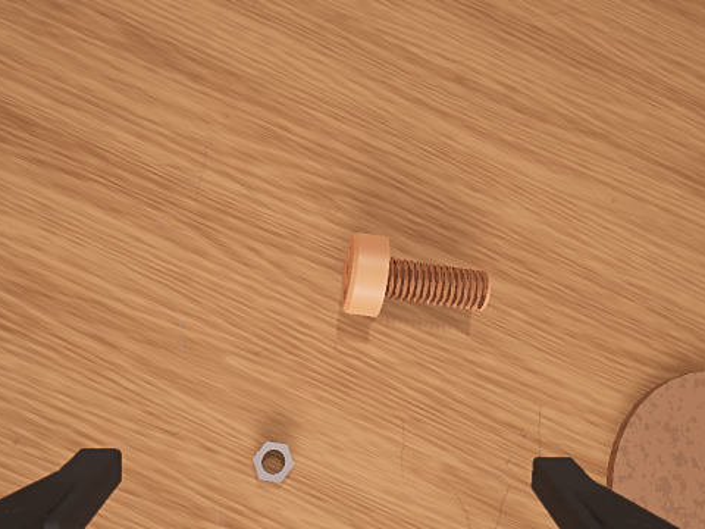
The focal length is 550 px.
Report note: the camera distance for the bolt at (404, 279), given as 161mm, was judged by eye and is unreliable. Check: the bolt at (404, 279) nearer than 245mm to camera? Yes
